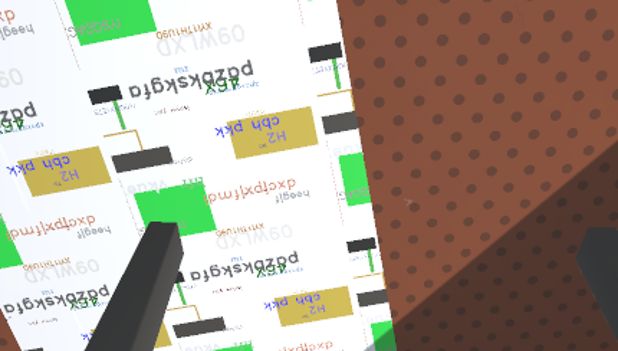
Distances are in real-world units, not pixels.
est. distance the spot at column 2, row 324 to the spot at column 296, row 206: 180 mm
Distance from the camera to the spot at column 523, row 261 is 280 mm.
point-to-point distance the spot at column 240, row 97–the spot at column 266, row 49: 26 mm
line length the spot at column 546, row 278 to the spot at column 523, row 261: 18 mm
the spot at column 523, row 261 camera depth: 280 mm
